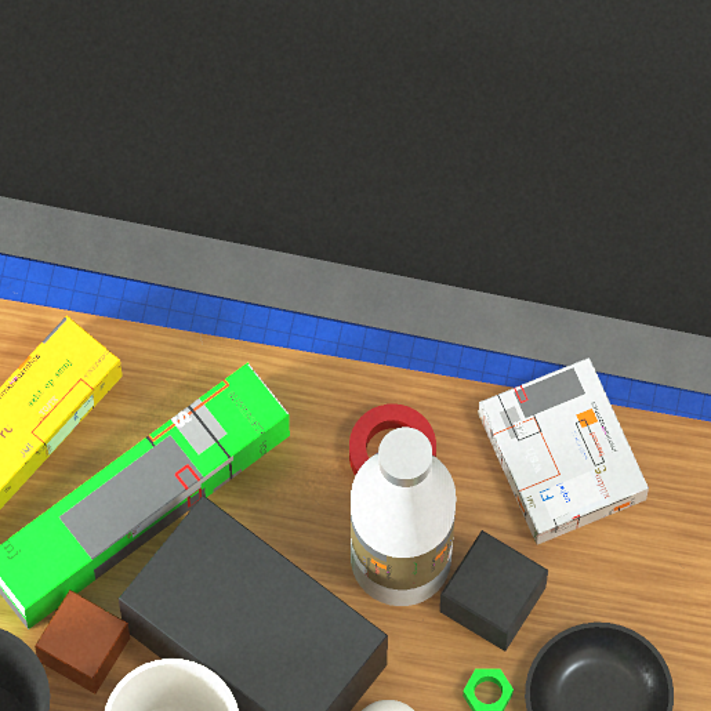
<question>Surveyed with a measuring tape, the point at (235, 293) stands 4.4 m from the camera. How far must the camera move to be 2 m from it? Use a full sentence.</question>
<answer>That comes to 2.4 m.</answer>
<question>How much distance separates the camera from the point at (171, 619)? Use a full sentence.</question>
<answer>In camera coordinates, the point at (171, 619) has a depth of 3.45 m.</answer>
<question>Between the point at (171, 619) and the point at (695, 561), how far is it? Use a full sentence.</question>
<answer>The Euclidean distance from the point at (695, 561) to the point at (171, 619) measures 0.35 m.</answer>
